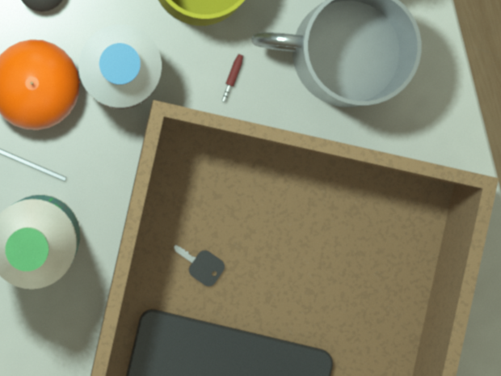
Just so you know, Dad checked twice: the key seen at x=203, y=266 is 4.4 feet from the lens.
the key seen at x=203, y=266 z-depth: 4.4 feet.
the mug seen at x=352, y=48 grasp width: 0.3 feet.
